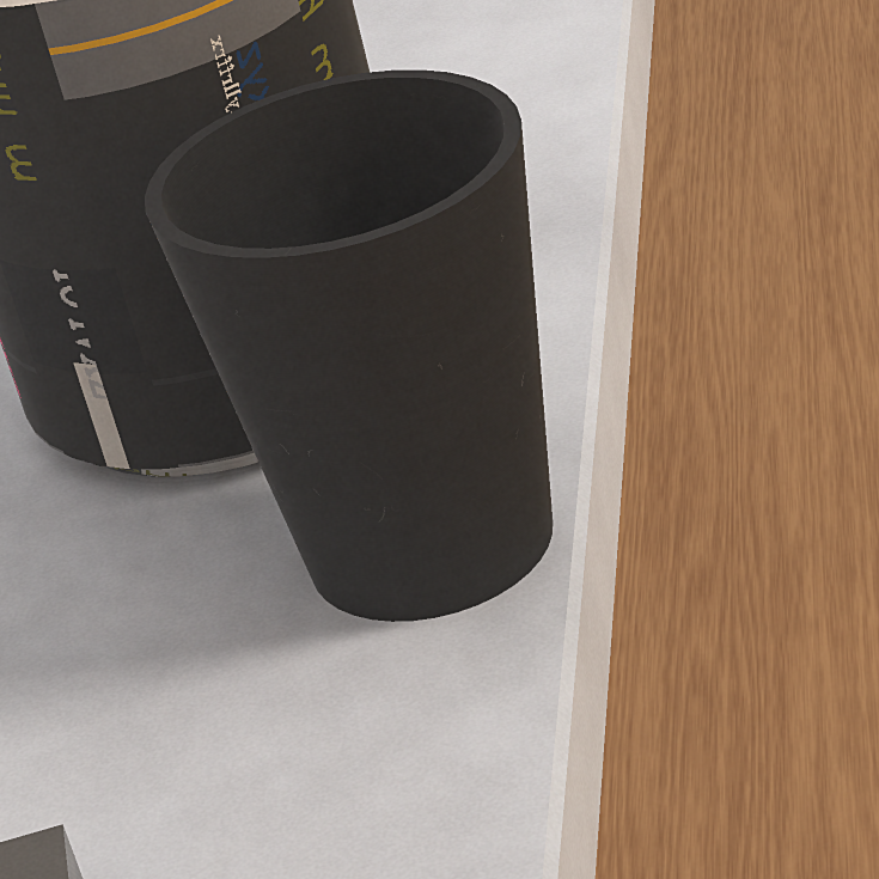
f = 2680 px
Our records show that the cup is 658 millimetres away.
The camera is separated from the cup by 658 millimetres.
